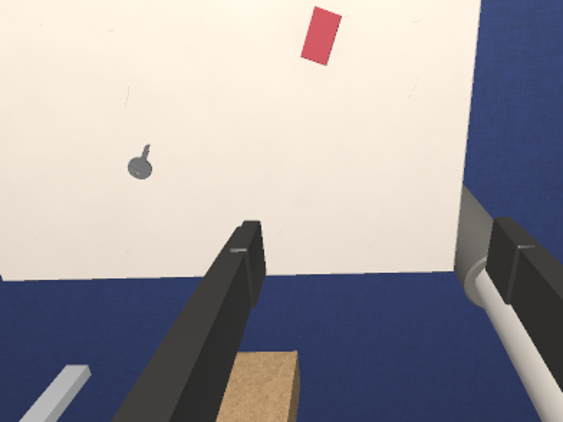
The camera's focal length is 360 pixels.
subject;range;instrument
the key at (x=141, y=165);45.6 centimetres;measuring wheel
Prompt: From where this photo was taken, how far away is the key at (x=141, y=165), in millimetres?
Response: 456

